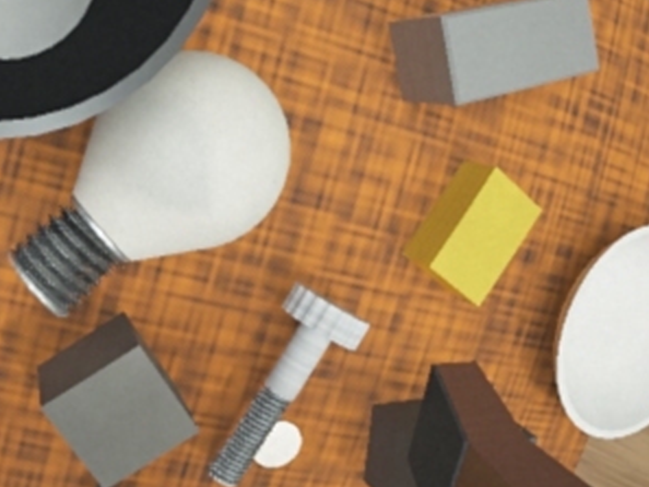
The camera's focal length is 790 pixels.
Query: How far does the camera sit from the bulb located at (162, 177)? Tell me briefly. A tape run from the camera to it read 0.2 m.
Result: The camera is 0.2 m from the bulb located at (162, 177).
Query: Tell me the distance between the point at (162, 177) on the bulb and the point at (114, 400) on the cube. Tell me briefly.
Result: 0.074 m
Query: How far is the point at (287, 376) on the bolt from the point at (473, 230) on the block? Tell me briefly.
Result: Straight line: 0.082 m.
